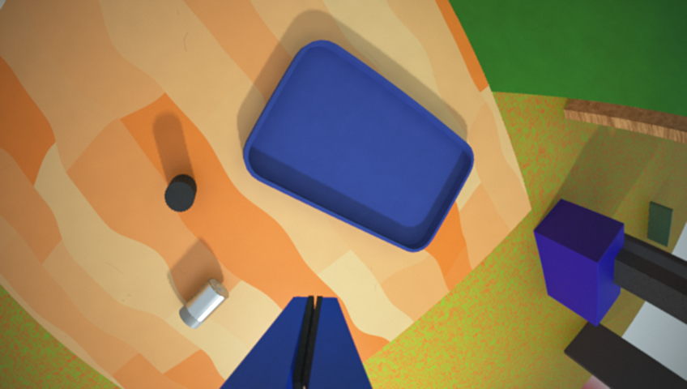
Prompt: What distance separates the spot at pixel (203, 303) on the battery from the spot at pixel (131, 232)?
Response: Around 9 centimetres.

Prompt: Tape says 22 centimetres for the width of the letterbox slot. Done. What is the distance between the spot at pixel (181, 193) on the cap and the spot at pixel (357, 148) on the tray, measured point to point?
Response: approx 17 centimetres

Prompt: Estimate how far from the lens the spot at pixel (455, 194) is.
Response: Its depth is about 36 centimetres.

